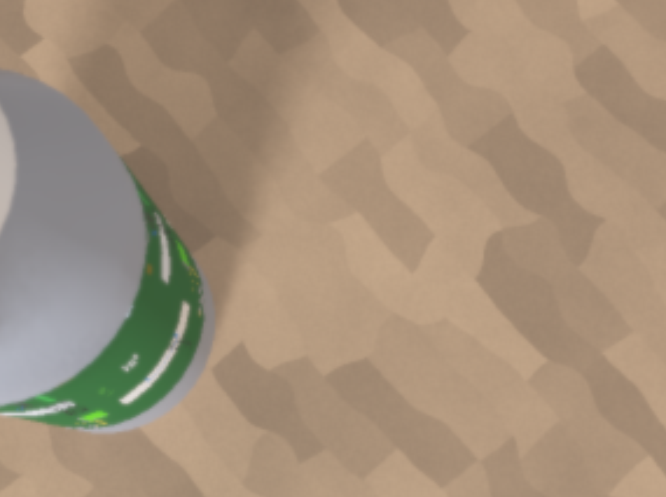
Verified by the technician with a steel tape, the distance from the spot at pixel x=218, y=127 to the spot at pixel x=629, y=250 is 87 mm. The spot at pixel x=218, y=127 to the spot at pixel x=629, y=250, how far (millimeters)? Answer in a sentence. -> The direct distance between the spot at pixel x=218, y=127 and the spot at pixel x=629, y=250 works out to 87 mm.
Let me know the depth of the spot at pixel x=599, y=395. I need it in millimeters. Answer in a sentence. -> Along the camera's viewing axis, the spot at pixel x=599, y=395 is 202 mm out.
